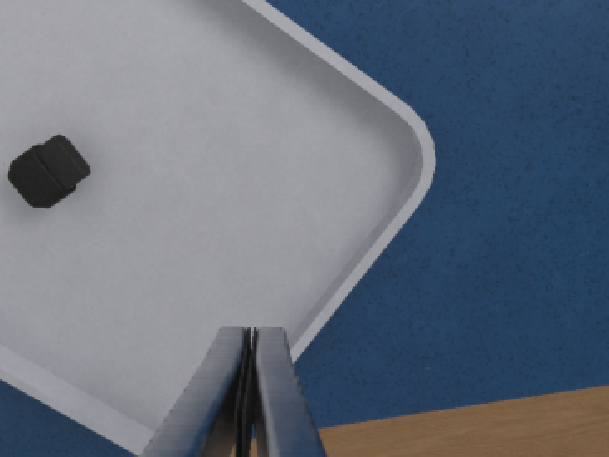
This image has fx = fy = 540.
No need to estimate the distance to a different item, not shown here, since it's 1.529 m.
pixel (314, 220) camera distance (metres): 0.28
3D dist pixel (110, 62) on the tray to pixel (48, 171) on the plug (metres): 0.06
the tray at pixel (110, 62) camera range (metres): 0.254
